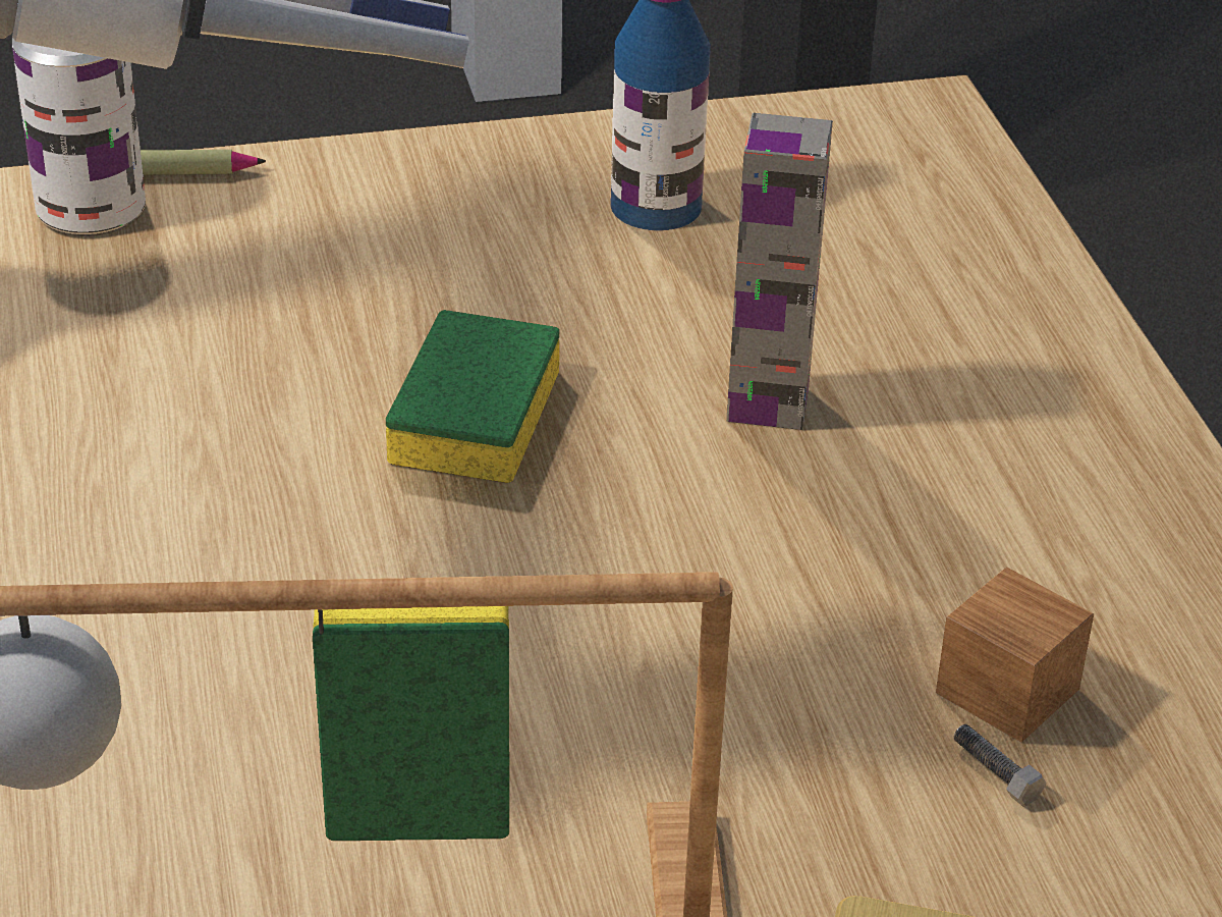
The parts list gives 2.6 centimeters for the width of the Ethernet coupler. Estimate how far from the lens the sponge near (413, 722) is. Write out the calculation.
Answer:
True size: about 7.4 cm
Edge pixels: (318, 725), (508, 722)
Size in the image = sqrt((508 - 318)^2 + (725 - 722)^2) = 190 px
Focal length: about 2470 px
Depth = focal length * true size / size in the image = 2470 * 7.4 / 190 = 96.2 cm
